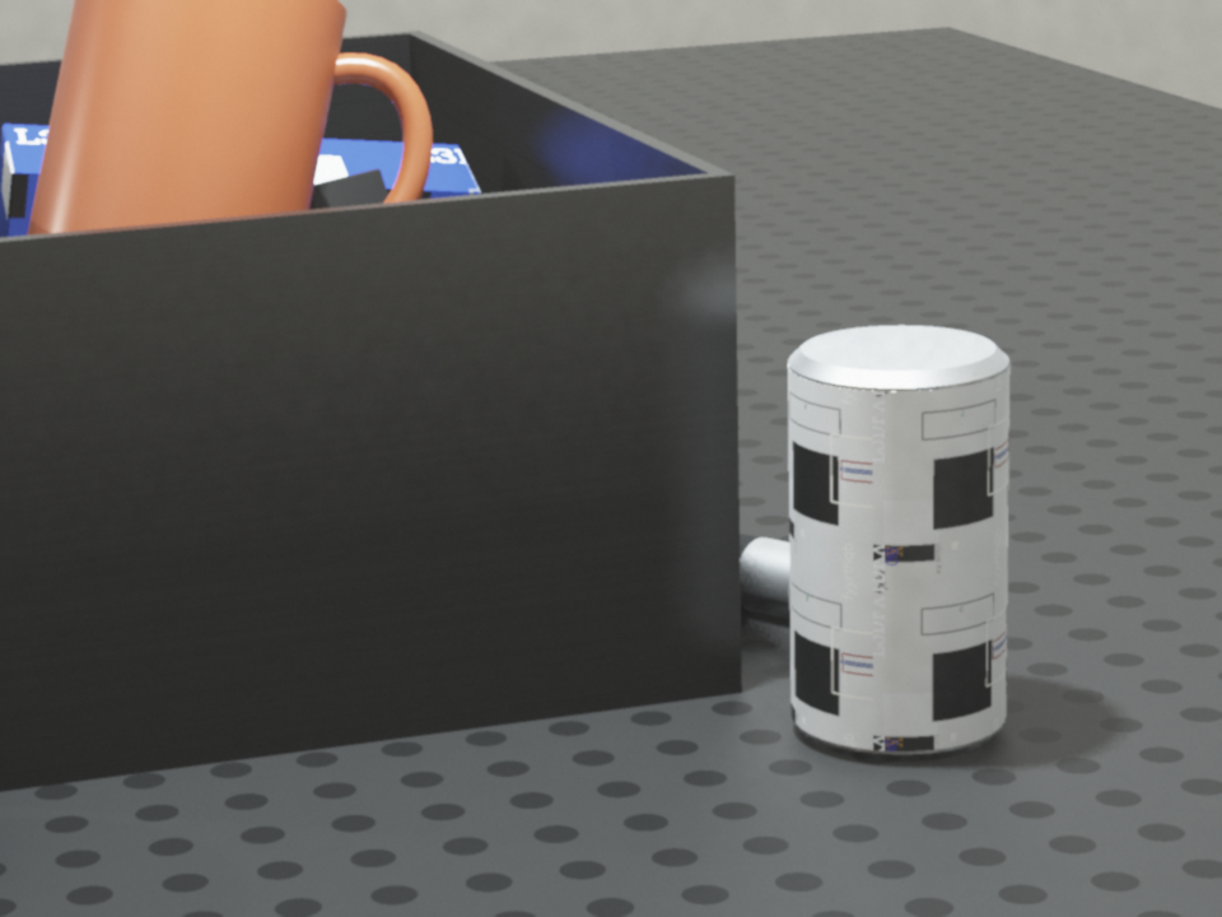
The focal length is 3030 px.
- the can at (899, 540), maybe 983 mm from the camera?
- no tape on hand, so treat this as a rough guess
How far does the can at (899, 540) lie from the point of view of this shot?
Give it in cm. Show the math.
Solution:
Real size ≈ 6.5 cm
Endpoints: (789, 543), (1007, 543)
Size in pixels = 1007 - 789 = 218 px
Distance from the camera = focal length * real size / size in pixels = 3030 * 6.5 / 218 = 90.3 cm
